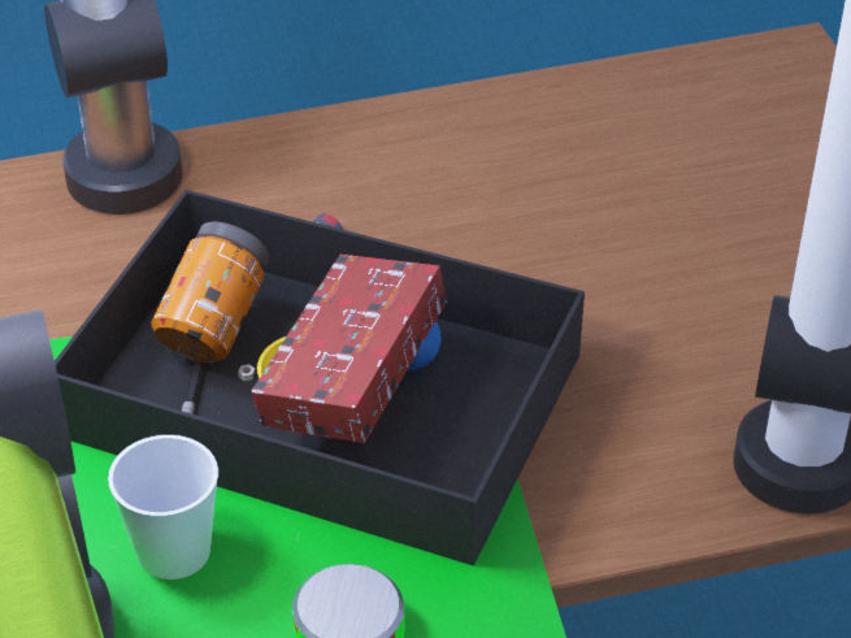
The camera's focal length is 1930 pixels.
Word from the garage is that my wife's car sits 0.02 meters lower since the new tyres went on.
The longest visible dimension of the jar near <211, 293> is 0.12 meters.
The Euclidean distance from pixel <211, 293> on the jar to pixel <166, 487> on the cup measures 0.19 meters.
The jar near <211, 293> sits 1.64 meters from the camera.
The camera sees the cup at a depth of 1.55 meters.
